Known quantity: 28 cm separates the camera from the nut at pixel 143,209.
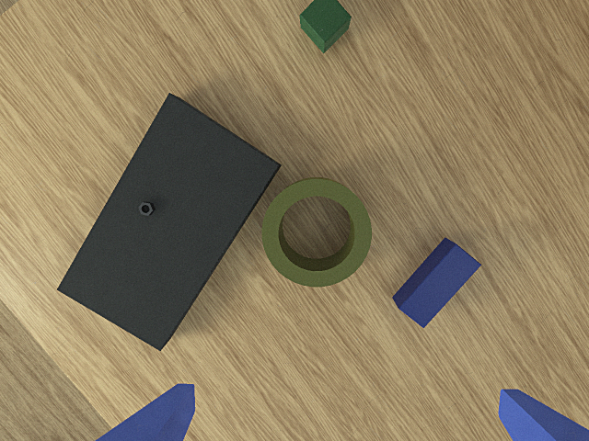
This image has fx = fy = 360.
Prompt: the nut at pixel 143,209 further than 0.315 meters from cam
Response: no

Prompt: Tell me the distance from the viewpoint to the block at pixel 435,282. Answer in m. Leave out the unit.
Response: 0.276

